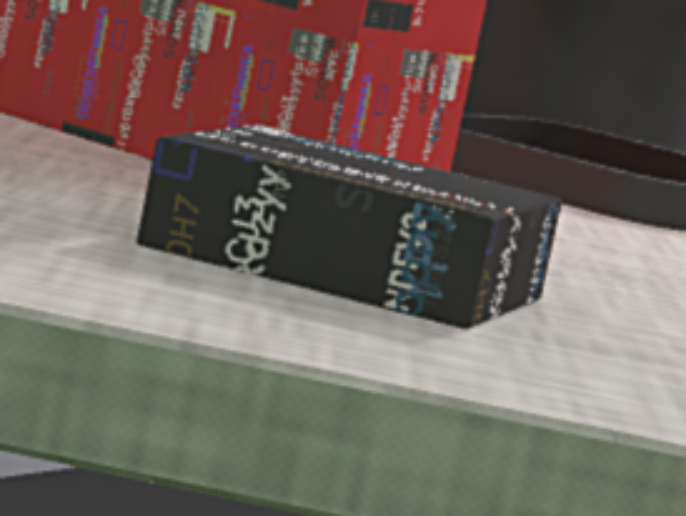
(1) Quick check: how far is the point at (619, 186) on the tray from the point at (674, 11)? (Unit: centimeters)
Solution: 28
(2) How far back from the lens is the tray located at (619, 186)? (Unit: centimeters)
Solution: 94.9
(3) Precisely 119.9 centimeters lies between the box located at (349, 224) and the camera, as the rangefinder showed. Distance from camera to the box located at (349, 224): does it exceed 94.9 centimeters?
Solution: yes
